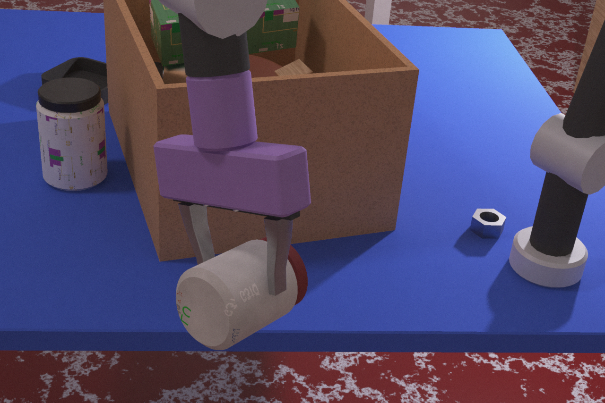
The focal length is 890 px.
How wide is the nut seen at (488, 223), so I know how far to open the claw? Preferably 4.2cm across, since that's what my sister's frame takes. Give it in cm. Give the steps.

Distance ≈ 112.3 cm
Opposite edges: (472, 220), (504, 226)
Apparent size = √((504 - 472)² + (226 - 220)²) = 33 px
Real size = distance · apparent size / focal length = 112.3 · 33 / 890 = 4.2 cm
